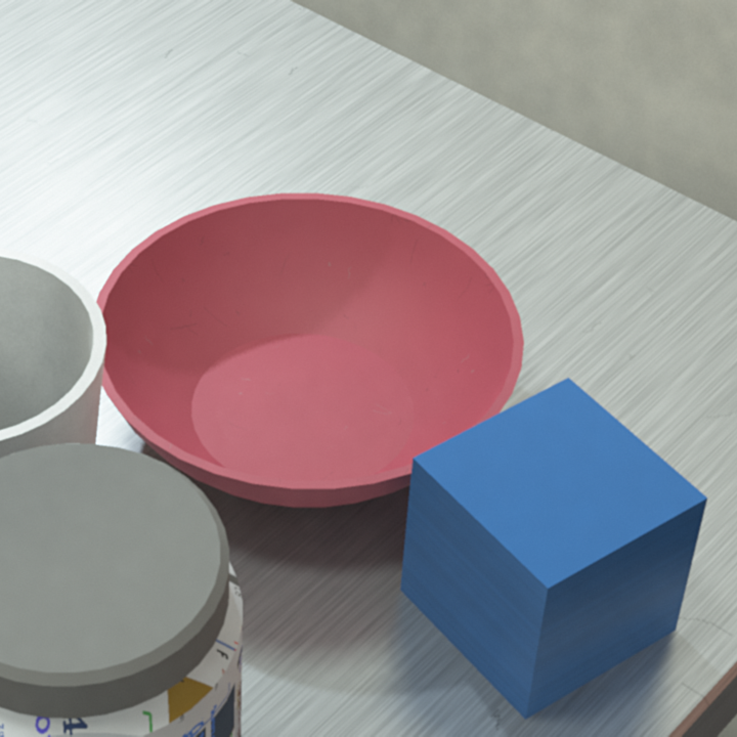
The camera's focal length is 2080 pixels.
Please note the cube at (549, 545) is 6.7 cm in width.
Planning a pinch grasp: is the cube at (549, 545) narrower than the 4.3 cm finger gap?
no
